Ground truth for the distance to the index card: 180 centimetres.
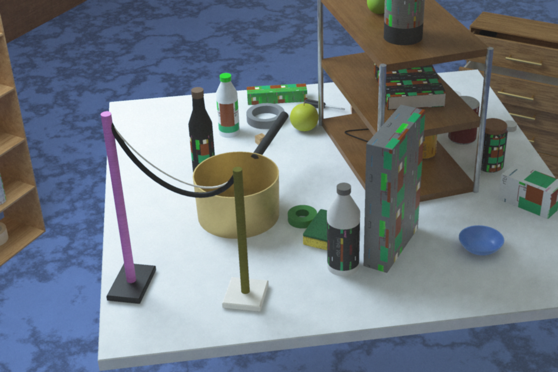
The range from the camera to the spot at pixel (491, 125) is 226 centimetres.
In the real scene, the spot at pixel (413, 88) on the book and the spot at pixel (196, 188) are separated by 57 centimetres, point to point.
